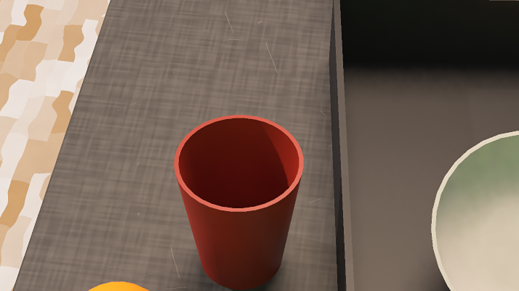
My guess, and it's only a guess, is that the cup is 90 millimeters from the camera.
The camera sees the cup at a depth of 792 millimeters.
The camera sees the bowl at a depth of 788 millimeters.
